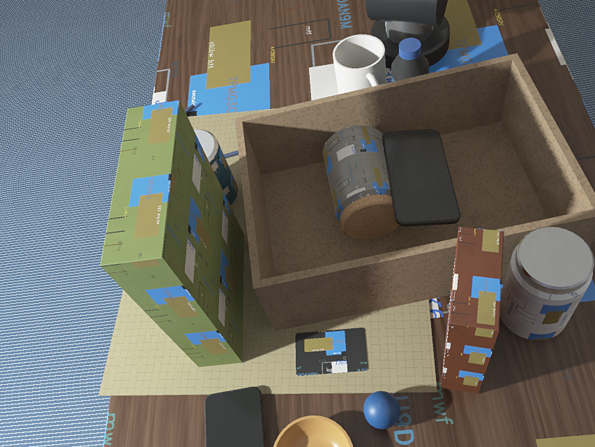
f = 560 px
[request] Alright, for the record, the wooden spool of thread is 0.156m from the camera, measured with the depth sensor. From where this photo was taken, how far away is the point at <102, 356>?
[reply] 1.509m
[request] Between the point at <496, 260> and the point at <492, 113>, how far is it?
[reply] 0.367m
